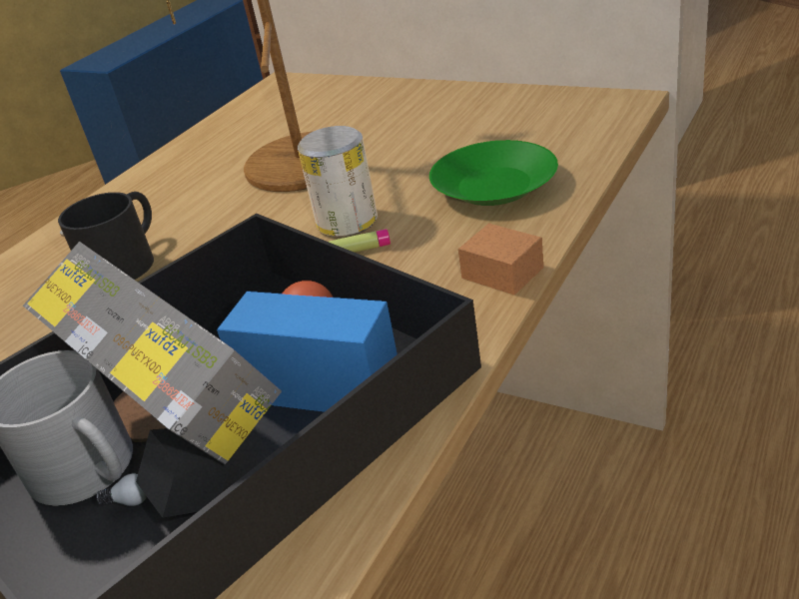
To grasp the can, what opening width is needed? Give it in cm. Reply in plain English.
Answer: Probably around 7.1 cm.
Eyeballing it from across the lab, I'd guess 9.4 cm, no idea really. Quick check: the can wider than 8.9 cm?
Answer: no
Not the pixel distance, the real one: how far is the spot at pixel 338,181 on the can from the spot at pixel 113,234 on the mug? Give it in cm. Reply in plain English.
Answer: It comes to 25.7 cm.
